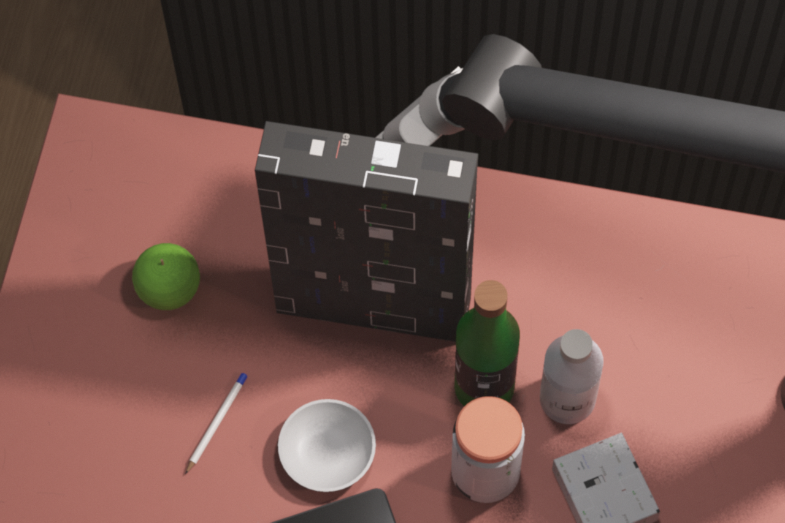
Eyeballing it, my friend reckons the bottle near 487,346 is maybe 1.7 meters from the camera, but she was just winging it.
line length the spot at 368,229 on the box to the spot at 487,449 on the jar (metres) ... 0.23
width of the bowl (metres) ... 0.09
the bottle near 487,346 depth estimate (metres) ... 2.09
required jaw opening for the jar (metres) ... 0.07
